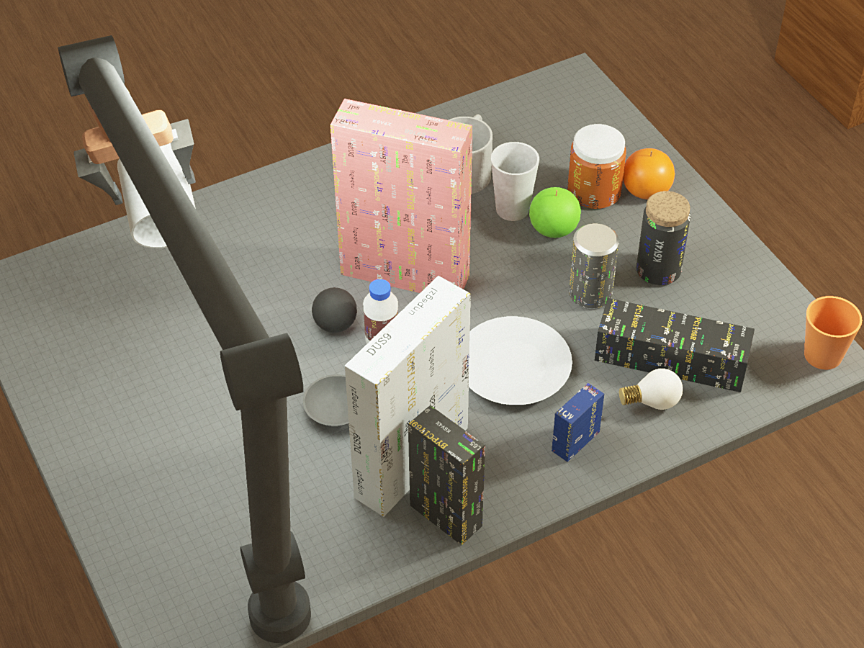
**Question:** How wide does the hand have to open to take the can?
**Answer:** 0.06 meters.

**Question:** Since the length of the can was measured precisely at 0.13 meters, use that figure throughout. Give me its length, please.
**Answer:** 0.13 meters.

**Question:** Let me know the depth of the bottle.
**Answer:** 2.21 meters.

